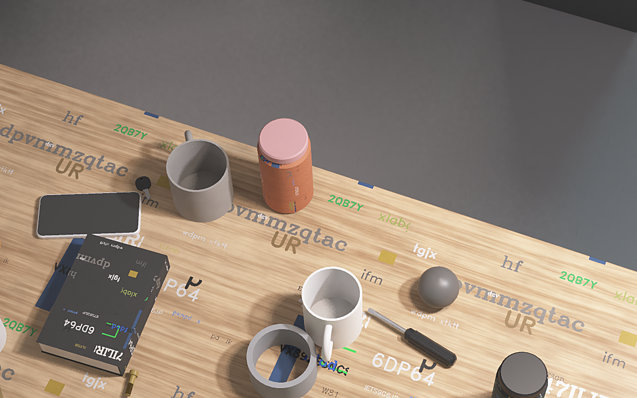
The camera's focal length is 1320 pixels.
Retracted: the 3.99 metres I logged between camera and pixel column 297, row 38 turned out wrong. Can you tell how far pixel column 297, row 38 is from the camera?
3.06 metres

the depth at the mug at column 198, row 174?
1.92 metres

